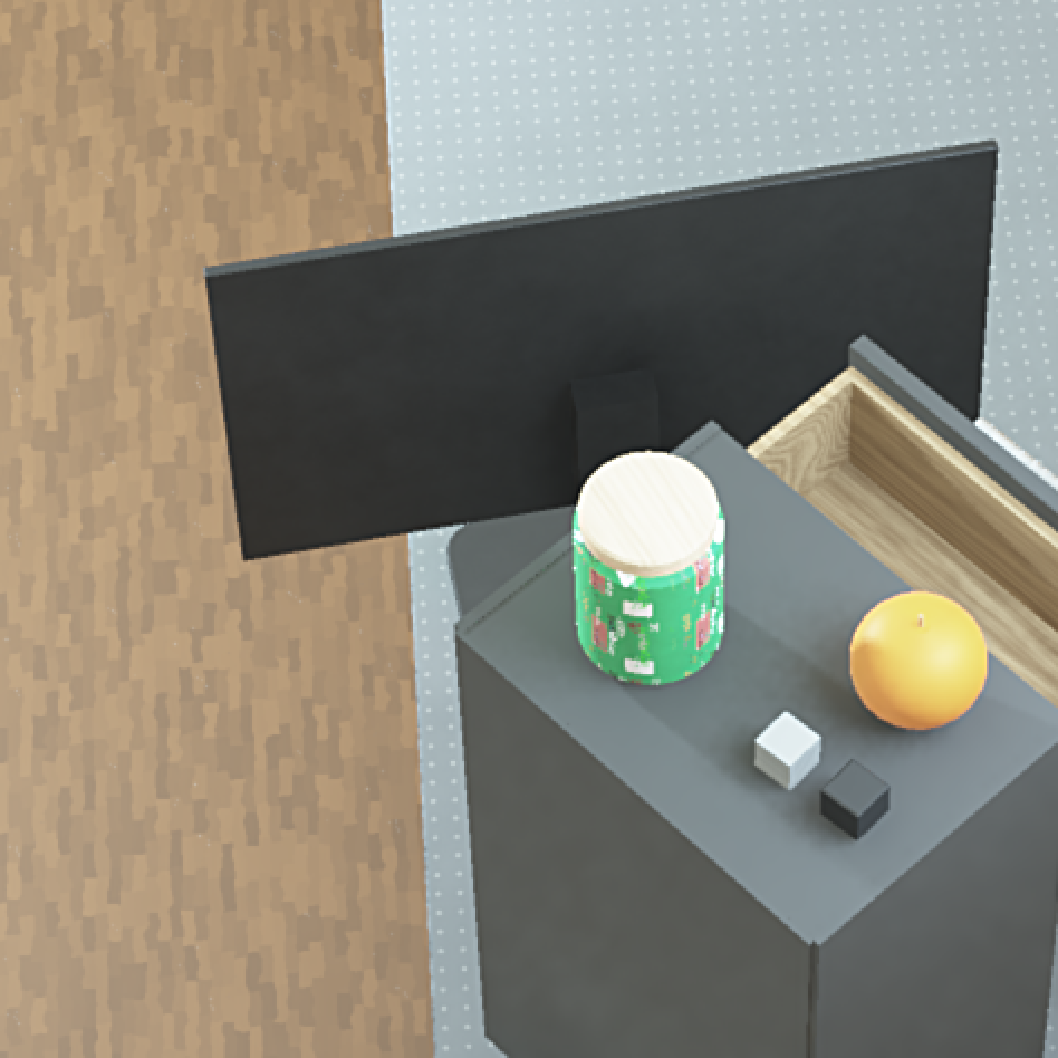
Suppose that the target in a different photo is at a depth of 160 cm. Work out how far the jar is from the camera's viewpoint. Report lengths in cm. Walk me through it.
Actual size ~ 8.3 cm
Edges: (576, 569), (722, 569)
Size in the image = 722 - 576 = 146 px
Focal length ~ 5180 px
Distance from the camera = focal length * actual size / size in the image = 5180 * 8.3 / 146 = 294.5 cm
